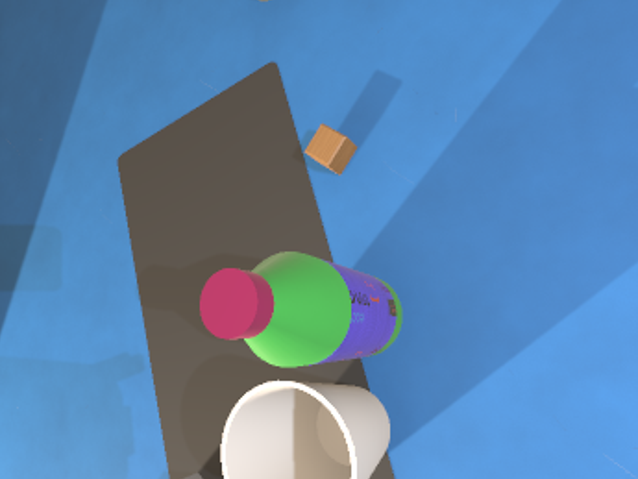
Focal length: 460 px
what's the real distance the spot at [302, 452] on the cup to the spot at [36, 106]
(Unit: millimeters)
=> approximately 522 millimetres
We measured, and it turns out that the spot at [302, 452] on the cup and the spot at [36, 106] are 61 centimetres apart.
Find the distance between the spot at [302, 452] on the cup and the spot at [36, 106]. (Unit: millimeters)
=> 610 millimetres
